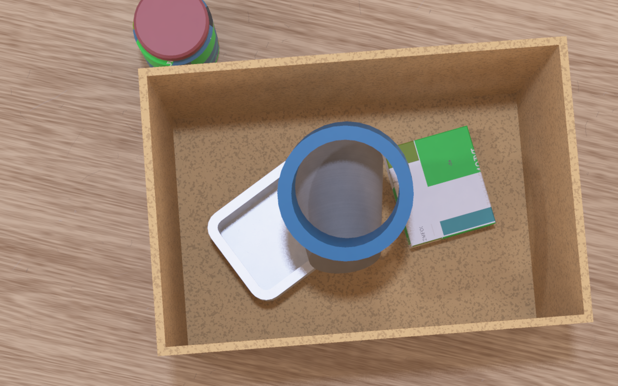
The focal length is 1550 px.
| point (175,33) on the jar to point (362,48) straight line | 190 millimetres. |
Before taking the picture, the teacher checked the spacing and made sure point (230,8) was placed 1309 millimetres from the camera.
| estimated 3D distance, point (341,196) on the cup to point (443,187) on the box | 141 millimetres. |
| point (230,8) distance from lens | 1309 millimetres. |
